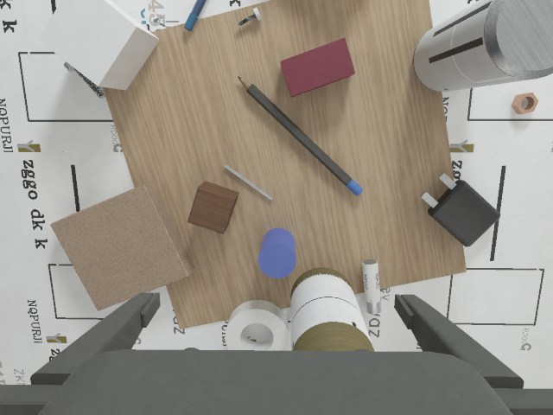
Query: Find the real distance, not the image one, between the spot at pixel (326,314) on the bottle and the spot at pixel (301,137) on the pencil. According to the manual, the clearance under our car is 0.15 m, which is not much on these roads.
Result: About 0.15 m.
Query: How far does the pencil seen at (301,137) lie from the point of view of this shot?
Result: 0.345 m or so.
